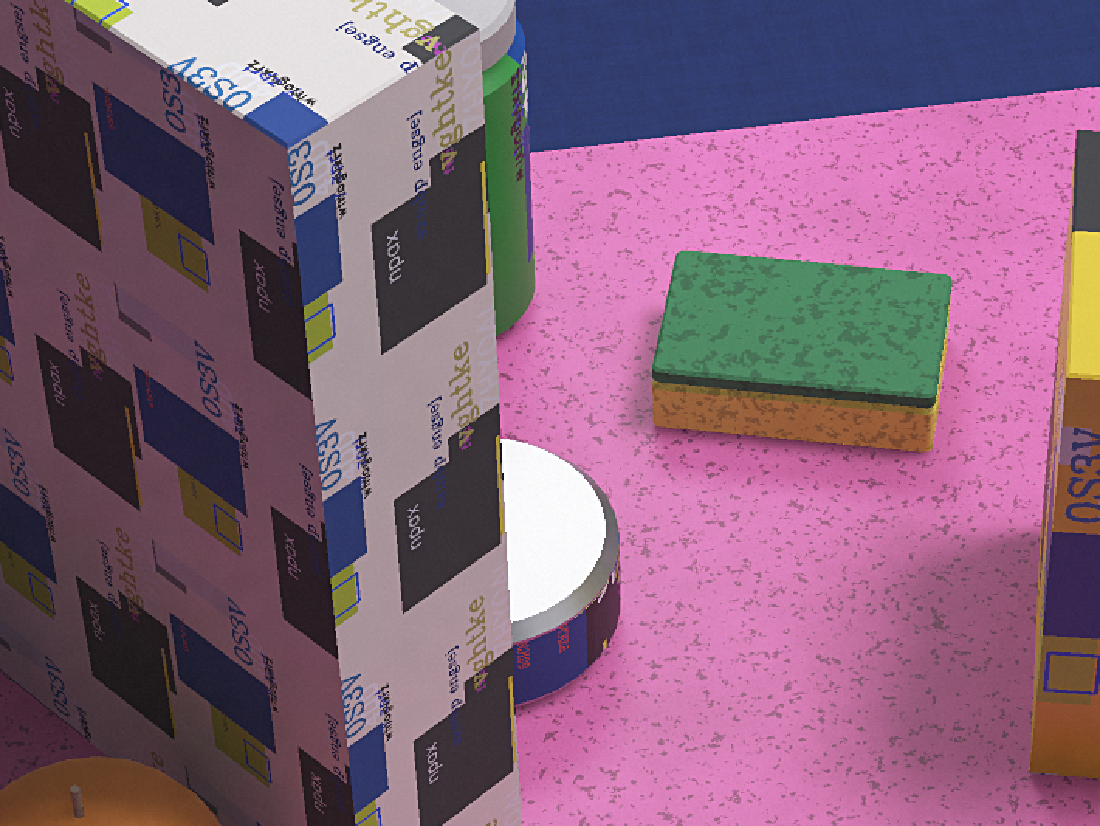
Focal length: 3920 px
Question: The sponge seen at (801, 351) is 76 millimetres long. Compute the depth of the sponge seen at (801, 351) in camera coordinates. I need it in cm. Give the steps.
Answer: Physical size ≈ 7.6 cm (your figure)
Endpoints: (658, 336), (944, 364)
Size in pixels = √((944 - 658)² + (364 - 336)²) = 287 px
Depth = focal length × physical size / size in pixels = 3920 × 7.6 / 287 = 103.8 cm
